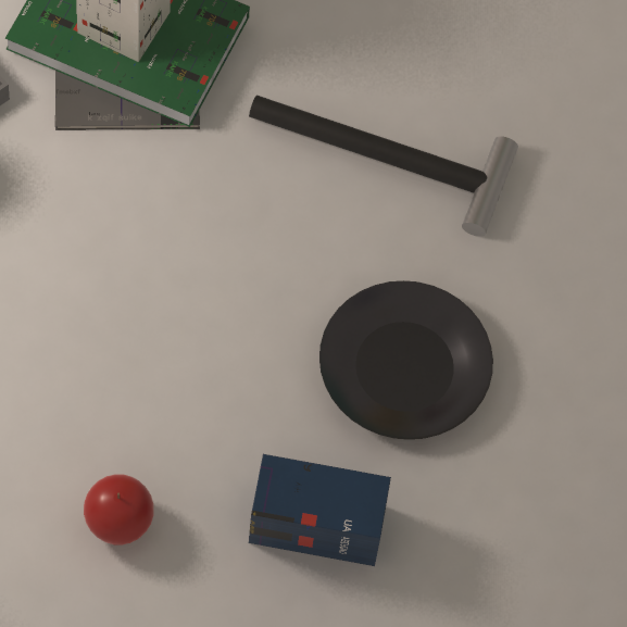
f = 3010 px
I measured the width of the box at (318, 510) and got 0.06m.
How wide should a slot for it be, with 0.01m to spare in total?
Going by the figure you gave, it's 0.07m.
